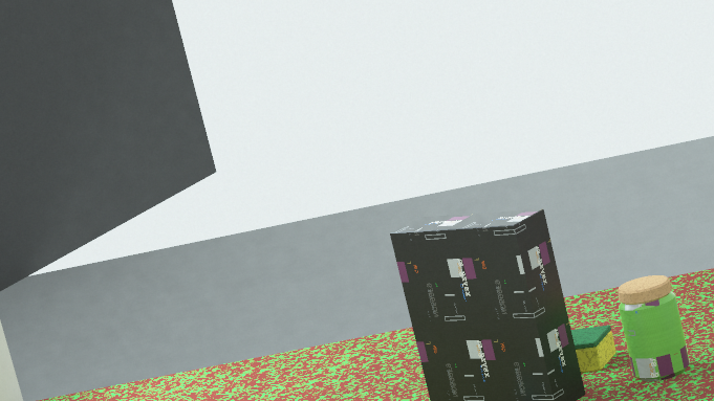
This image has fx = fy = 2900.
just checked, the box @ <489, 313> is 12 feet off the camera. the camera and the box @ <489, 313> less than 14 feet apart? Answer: Yep.
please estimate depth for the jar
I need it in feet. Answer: 12 feet.
